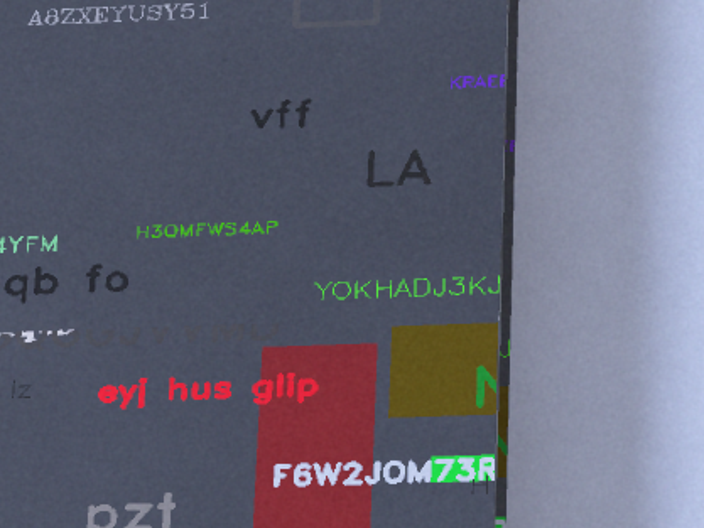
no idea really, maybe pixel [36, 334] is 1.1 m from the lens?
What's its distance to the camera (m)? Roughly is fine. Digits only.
0.94
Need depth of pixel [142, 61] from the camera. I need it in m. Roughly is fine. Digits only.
0.96
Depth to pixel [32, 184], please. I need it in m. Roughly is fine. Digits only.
0.95
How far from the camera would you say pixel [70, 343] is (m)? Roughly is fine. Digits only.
0.93
